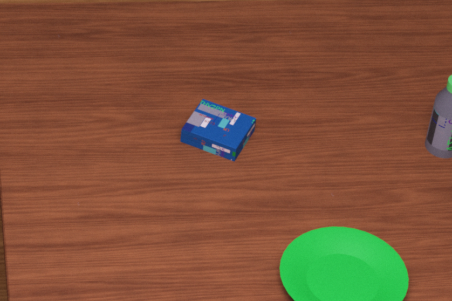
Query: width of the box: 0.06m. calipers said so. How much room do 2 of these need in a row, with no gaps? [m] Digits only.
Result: 0.12
